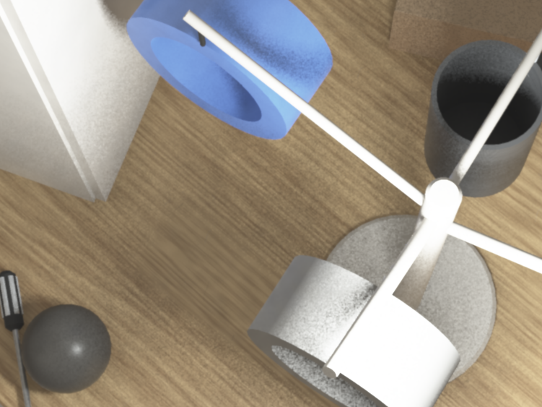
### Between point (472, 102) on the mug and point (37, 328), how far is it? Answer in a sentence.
The distance from point (472, 102) on the mug to point (37, 328) is 323 mm.

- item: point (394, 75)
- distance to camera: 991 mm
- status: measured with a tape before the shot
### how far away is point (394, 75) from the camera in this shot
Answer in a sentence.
The camera is separated from point (394, 75) by 991 mm.

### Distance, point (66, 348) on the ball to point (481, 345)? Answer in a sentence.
Point (66, 348) on the ball and point (481, 345) are 283 mm apart.

